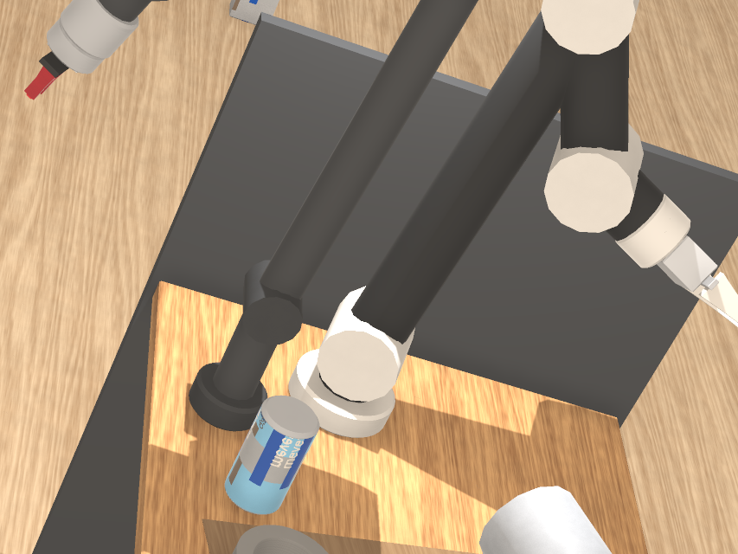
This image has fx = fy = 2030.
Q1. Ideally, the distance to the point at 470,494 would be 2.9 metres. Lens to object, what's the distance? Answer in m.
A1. 2.37 metres

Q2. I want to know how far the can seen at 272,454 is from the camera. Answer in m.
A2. 2.14 metres

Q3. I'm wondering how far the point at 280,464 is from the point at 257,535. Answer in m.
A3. 0.09 metres

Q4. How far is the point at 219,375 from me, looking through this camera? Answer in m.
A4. 2.28 metres

